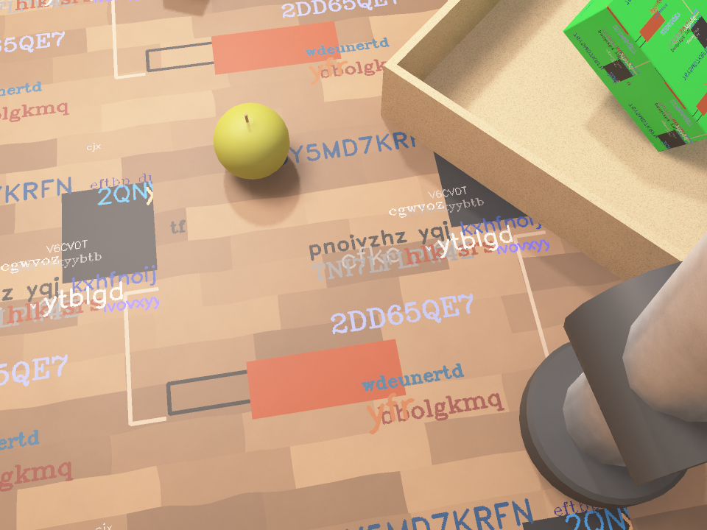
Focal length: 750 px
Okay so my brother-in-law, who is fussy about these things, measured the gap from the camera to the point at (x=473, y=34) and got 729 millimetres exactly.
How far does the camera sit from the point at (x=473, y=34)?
729 millimetres

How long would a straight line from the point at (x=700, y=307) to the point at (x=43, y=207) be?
548 millimetres

